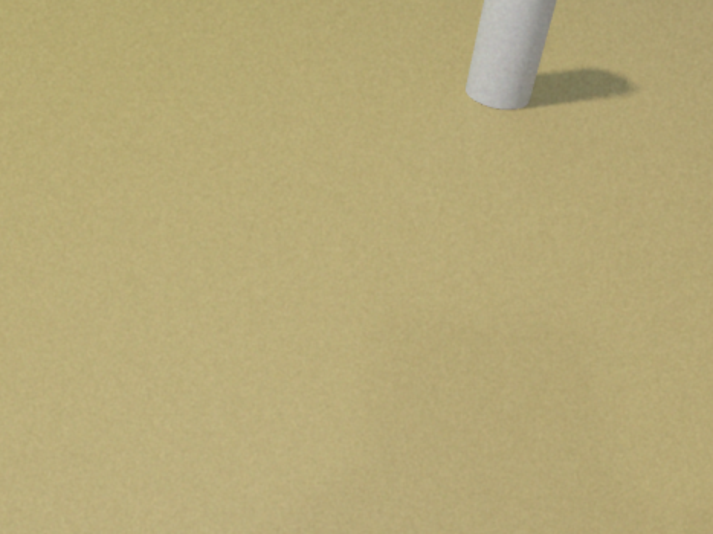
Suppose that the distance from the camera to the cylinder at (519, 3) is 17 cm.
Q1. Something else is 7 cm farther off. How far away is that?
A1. 24 cm.

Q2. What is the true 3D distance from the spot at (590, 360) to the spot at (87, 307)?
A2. Around 8 cm.

